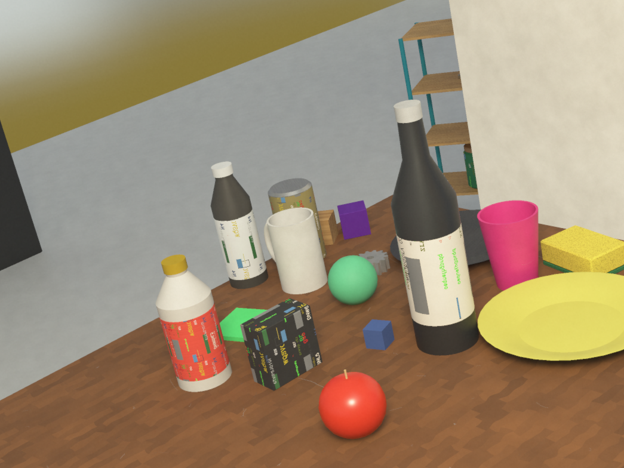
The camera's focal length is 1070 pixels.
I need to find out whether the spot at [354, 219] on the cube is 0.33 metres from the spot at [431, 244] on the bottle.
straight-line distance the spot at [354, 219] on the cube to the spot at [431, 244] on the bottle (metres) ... 0.436
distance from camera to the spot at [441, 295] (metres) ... 1.236
